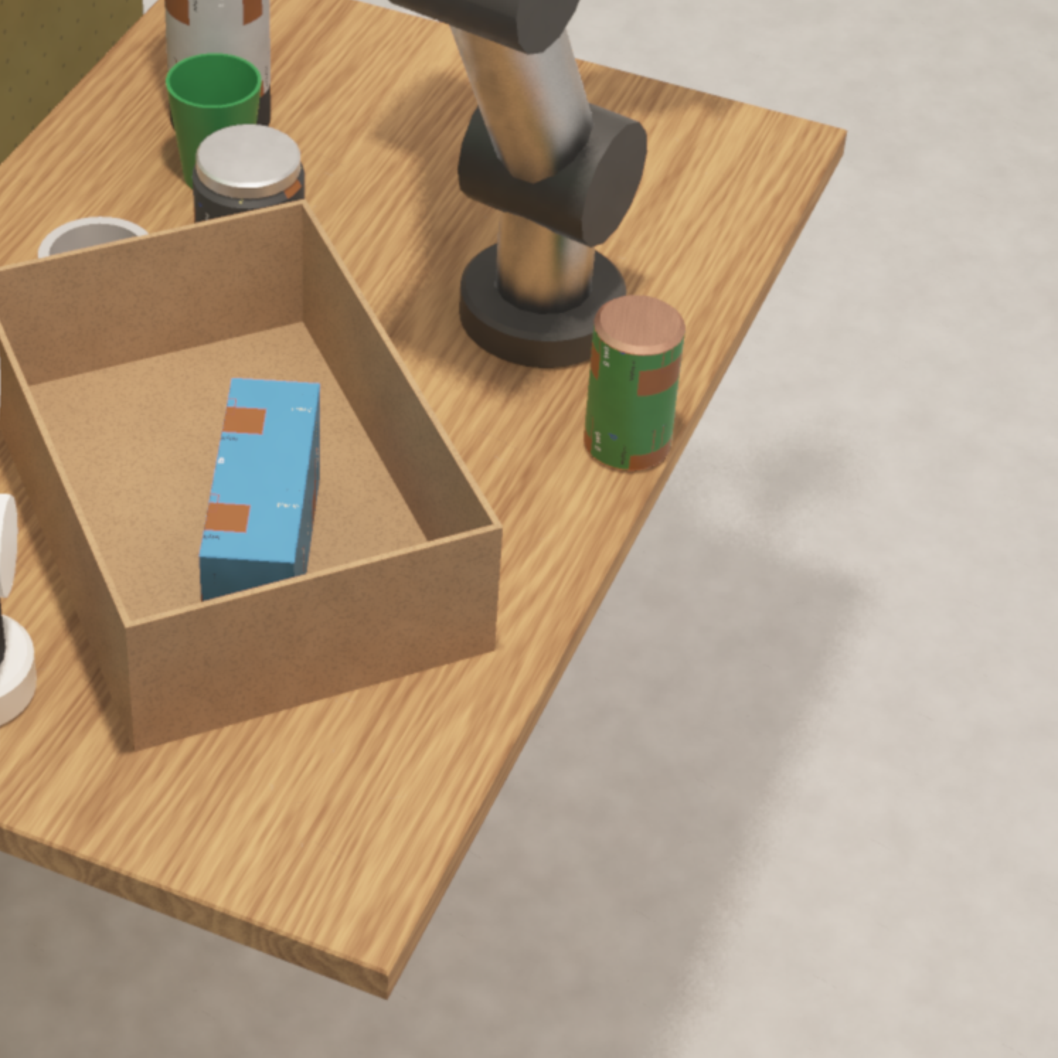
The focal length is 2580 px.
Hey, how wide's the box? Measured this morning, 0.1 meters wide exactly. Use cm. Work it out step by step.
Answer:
Actual size ≈ 10.0 cm, as given
So the width is 10.0 cm.
